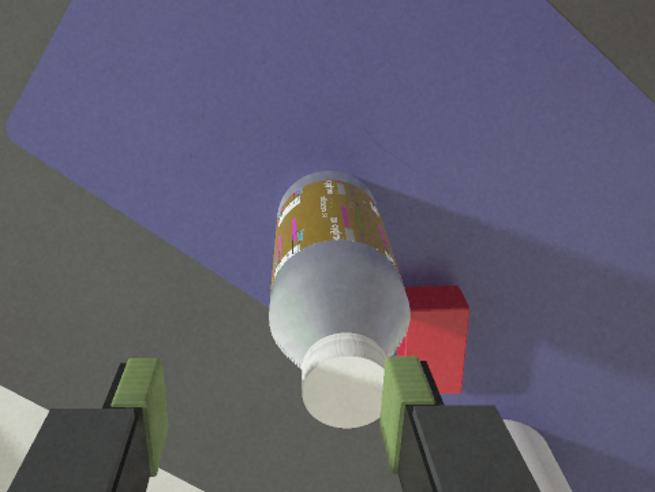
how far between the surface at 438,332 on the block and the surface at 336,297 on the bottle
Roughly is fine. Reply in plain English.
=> 0.14 m
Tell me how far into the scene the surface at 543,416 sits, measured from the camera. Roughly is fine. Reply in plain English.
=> It's roughly 0.39 m from the lens.
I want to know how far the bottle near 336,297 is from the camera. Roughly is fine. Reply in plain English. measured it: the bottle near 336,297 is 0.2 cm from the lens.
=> Roughly 0.2 m. The 0.2 cm figure must have the wrong number or unit.
